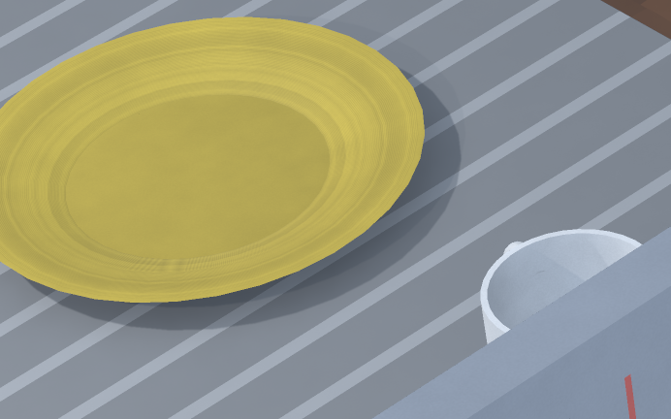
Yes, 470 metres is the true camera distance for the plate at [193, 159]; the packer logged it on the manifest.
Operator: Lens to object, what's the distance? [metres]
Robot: That 470 metres doesn't fit this picture. I'd estimate 2.092 metres.
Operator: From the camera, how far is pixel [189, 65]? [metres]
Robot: 2.146 metres.
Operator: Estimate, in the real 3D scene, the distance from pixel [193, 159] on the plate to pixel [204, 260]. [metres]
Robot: 0.086 metres.
